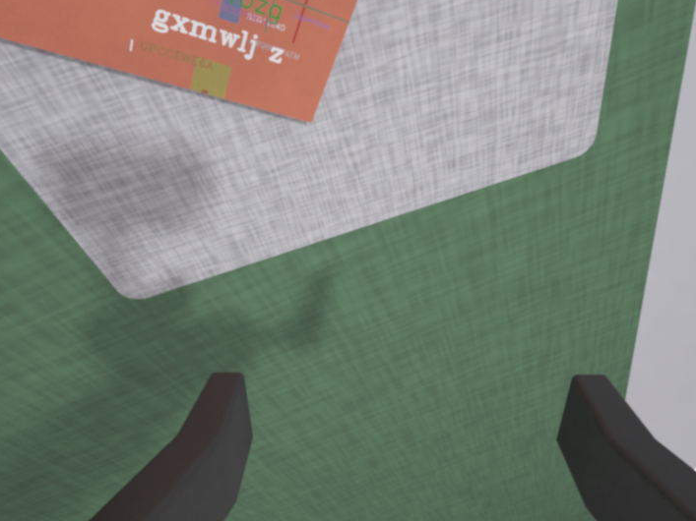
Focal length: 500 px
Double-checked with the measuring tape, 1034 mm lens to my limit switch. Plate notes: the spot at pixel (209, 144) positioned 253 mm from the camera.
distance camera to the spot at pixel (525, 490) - 717 mm
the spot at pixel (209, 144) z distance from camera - 253 mm
